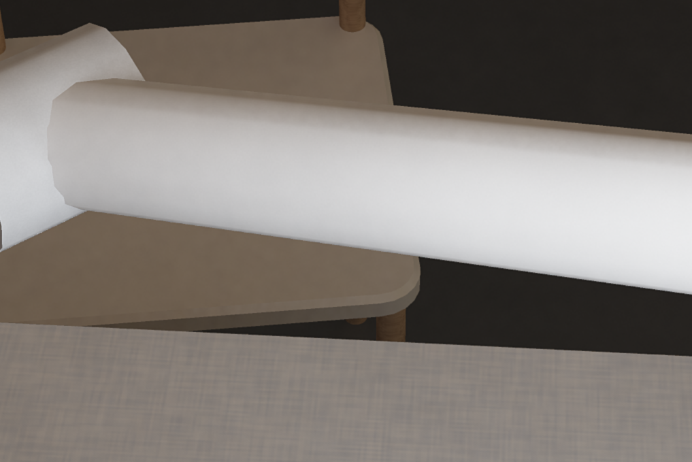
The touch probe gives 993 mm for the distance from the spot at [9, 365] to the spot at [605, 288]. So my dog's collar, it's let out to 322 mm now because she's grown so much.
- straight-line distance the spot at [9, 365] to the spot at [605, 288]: 993 mm
